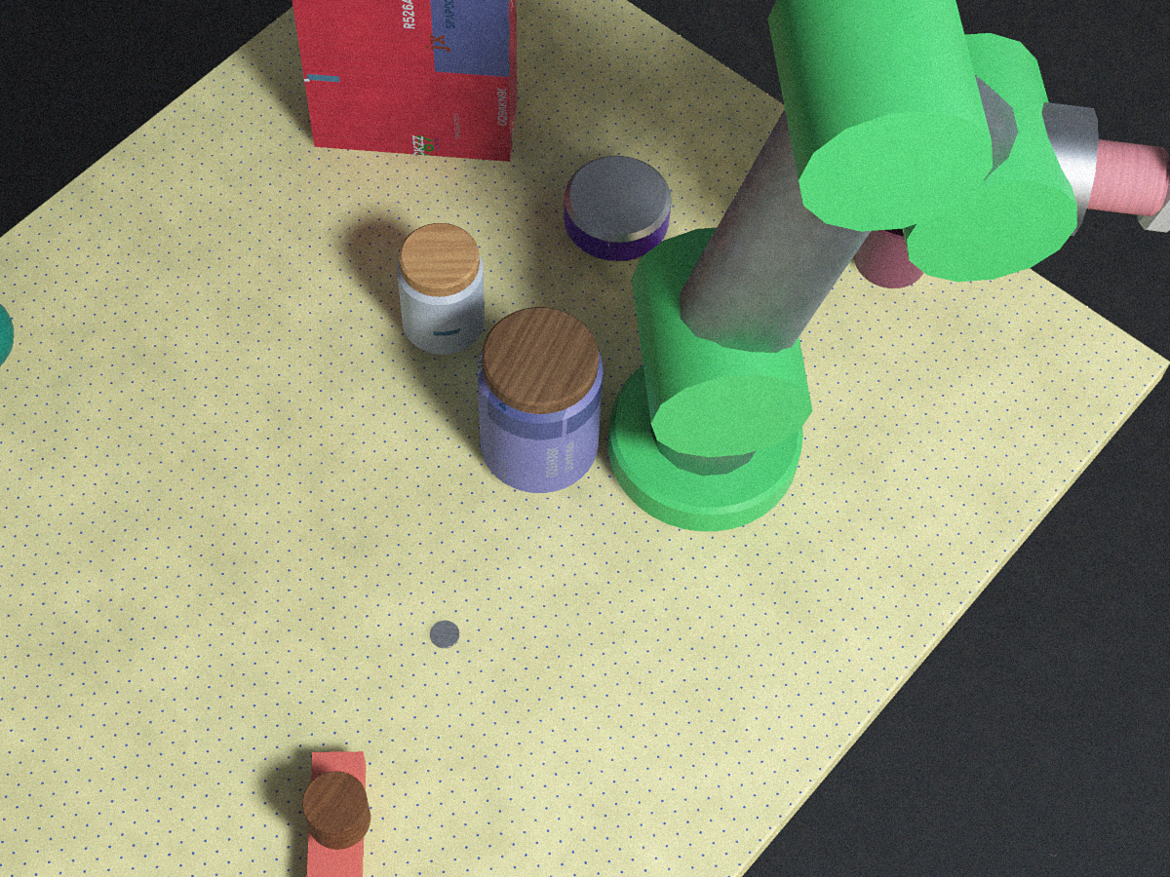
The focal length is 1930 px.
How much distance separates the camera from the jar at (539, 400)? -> 133 cm
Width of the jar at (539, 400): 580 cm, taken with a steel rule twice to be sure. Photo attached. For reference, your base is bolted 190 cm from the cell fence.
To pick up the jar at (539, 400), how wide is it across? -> 580 cm can't be right. It looks like about 9 cm.
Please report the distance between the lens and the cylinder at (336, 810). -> 125 cm
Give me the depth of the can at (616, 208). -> 153 cm
